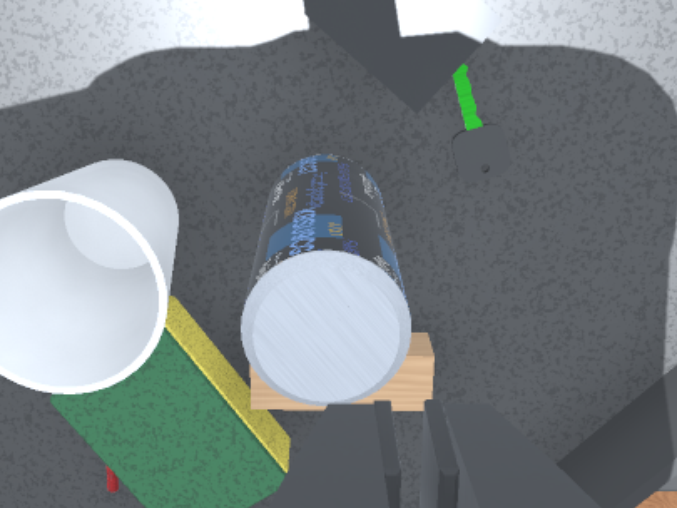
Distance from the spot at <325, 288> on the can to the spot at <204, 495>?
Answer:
approx 18.3 centimeters
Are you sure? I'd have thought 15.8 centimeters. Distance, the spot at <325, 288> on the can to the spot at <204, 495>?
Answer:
Somewhere around 18.3 centimeters.
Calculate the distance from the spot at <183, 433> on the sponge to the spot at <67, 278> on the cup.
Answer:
Looks like 8.8 centimeters.
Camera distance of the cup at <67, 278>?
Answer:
About 35.5 centimeters.
